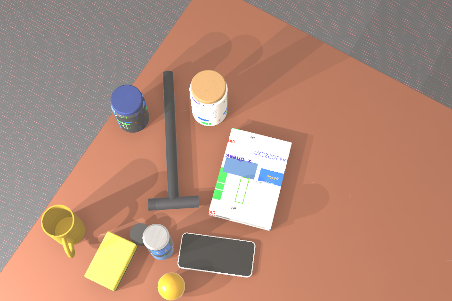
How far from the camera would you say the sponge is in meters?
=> 1.34 m
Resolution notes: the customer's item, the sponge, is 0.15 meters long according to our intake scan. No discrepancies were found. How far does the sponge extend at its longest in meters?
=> 0.15 m
